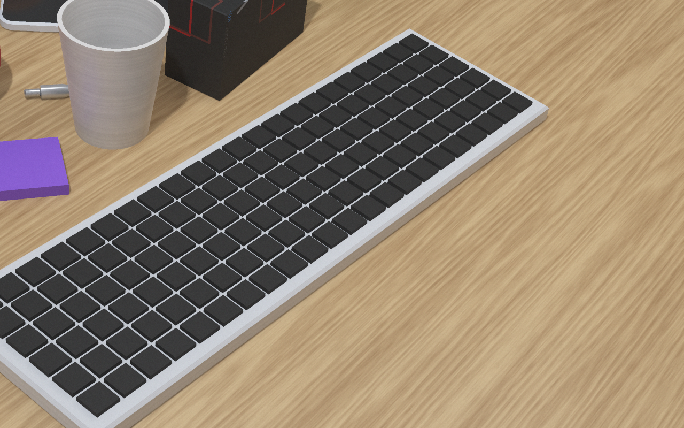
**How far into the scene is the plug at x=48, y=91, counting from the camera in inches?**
The camera is separated from the plug at x=48, y=91 by 35.3 in.

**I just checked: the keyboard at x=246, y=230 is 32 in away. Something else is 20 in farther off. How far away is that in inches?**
That comes to 52 in.

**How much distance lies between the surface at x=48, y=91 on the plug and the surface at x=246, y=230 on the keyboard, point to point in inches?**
A string stretched from the surface at x=48, y=91 on the plug to the surface at x=246, y=230 on the keyboard would measure 7.7 in.

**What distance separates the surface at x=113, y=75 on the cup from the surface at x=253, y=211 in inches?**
A string stretched from the surface at x=113, y=75 on the cup to the surface at x=253, y=211 would measure 4.9 in.

